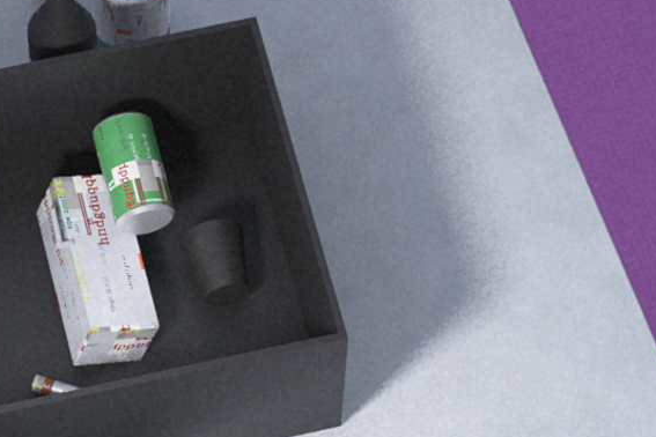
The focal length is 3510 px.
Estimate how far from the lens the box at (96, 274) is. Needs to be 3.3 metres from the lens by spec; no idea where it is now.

3.81 metres

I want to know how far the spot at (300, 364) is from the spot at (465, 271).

0.33 metres

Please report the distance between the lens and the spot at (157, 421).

3.7 metres

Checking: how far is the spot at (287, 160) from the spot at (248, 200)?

0.22 metres

